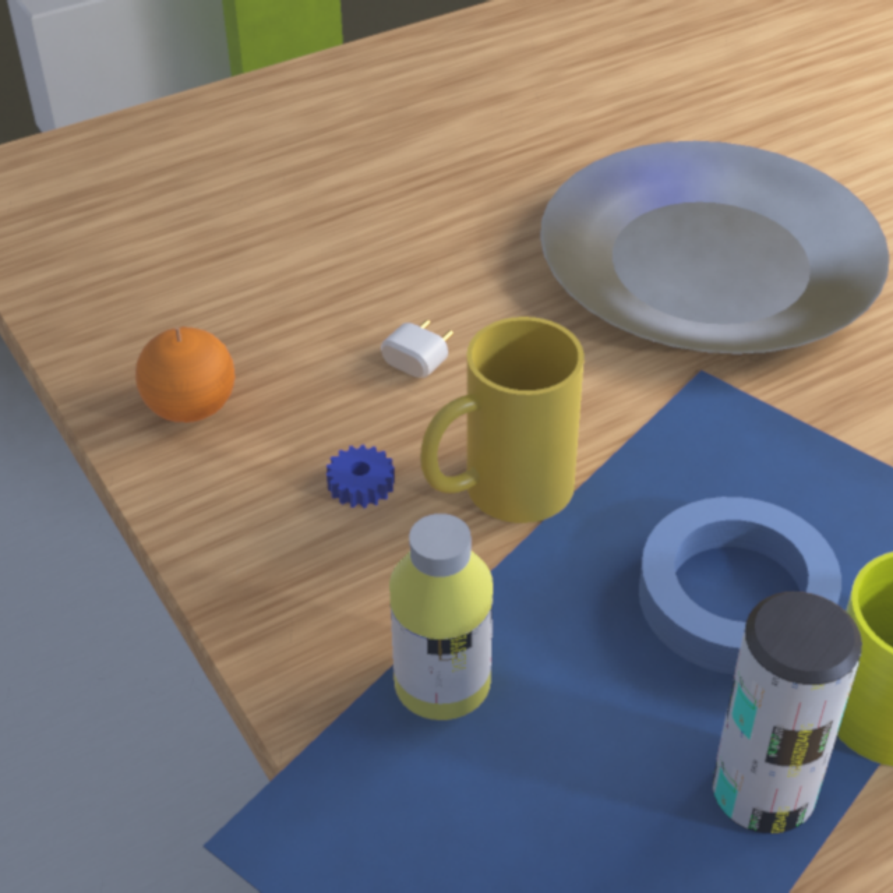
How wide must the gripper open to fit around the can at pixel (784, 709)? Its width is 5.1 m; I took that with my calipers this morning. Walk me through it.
5.1 m can't be right, so I'll go by the picture.
Depth ≈ 70.0 cm
Opposite edges: (730, 696), (837, 728)
Size in pixels = √((837 - 730)² + (728 - 696)²) = 112 px
Focal length ≈ 1500 px
True size = depth · size in pixels / focal length = 70.0 · 112 / 1500 = 5.2 cm
